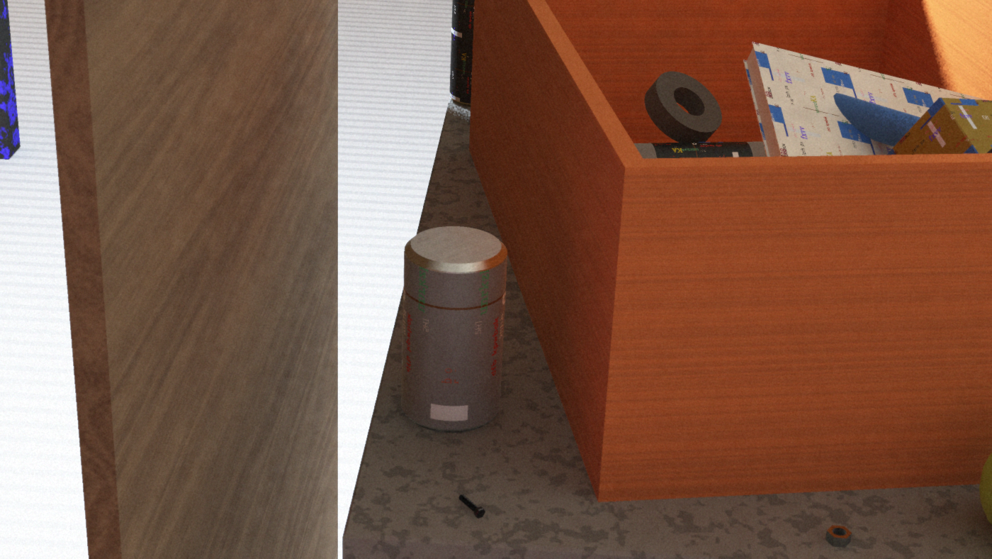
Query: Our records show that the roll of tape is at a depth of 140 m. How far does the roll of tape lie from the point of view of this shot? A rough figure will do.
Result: I think there's been a mix-up: it looks like 140 centimeters, not 140 m.
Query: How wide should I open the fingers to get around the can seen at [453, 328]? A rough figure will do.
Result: Something like 6 centimeters.
